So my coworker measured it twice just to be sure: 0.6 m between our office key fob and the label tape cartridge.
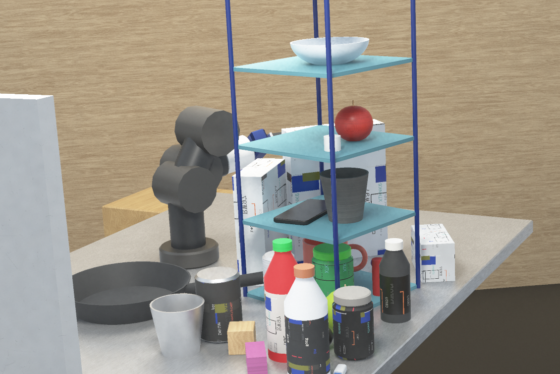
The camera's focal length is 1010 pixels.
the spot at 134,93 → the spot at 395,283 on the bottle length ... 2.6 m
